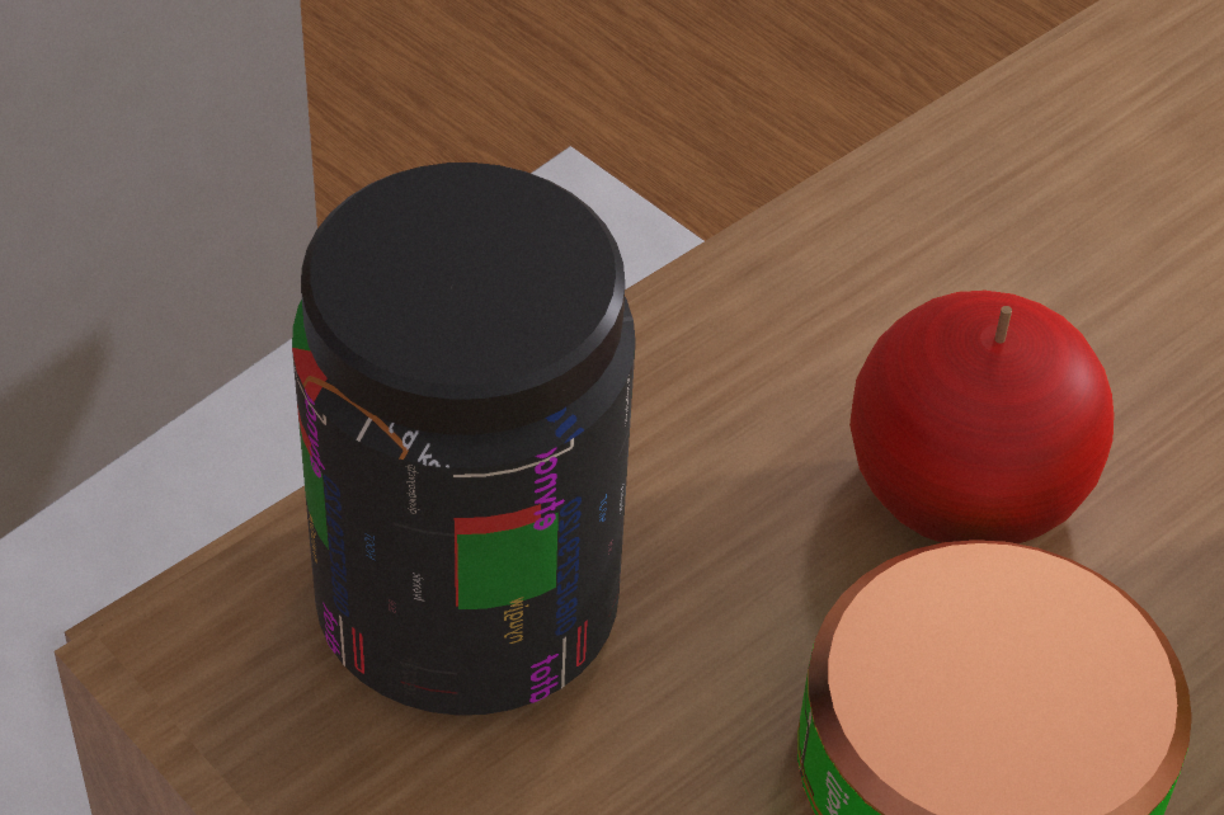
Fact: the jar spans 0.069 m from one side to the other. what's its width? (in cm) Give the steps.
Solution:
Physical size ≈ 6.9 cm (from the question)
Answer: 6.9 cm
